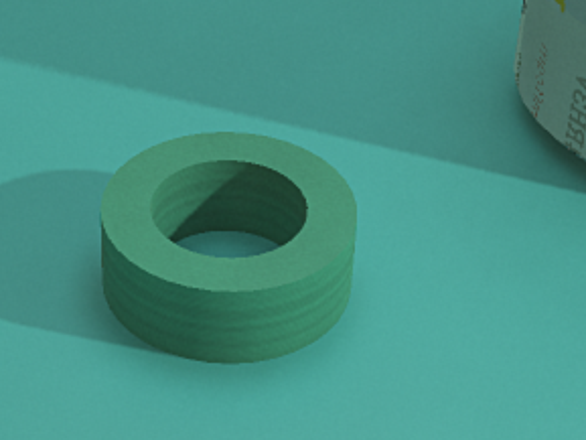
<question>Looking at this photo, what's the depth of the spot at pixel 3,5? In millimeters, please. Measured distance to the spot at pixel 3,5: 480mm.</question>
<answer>480mm</answer>
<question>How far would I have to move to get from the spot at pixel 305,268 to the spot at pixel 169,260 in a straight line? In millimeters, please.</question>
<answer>27mm</answer>
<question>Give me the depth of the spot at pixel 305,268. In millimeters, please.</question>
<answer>374mm</answer>
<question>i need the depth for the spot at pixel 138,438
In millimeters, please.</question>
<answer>362mm</answer>
